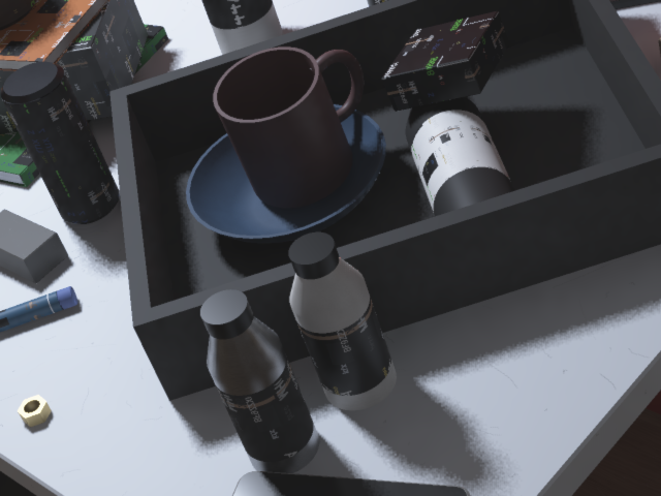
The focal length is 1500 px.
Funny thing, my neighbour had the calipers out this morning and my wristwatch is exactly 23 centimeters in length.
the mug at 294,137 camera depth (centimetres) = 111.6
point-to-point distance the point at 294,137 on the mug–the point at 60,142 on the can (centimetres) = 20
